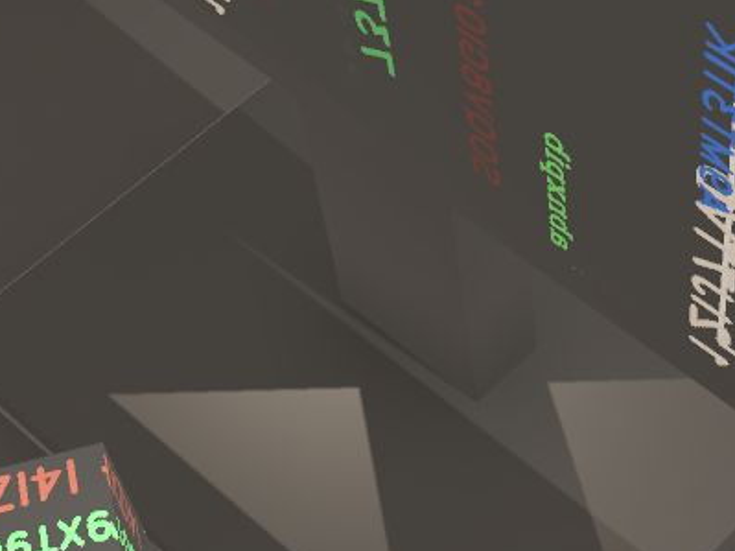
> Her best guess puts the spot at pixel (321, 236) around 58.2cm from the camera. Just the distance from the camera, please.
Looks like 55.9cm.
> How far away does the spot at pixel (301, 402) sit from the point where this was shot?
It's about 52.5cm away.
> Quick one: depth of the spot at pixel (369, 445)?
The depth is 51.4cm.
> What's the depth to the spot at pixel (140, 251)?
About 56.4cm from the camera.
